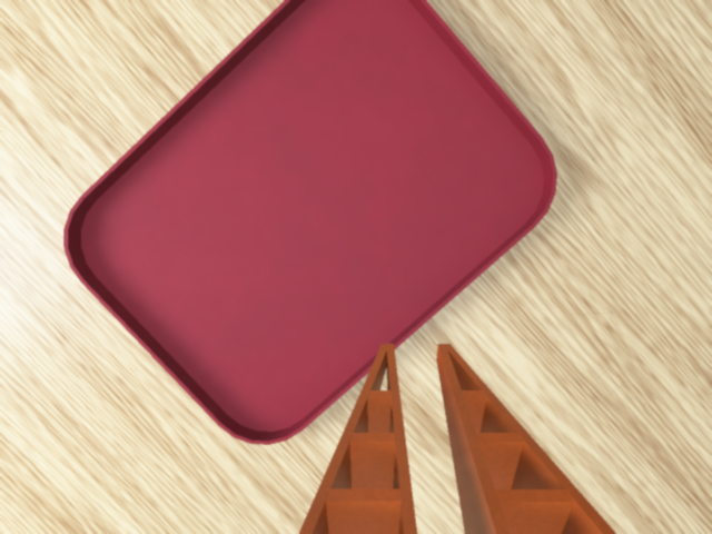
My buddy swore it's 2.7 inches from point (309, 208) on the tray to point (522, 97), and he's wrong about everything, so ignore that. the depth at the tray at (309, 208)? 8.9 inches
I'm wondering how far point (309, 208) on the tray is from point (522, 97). 4.9 inches
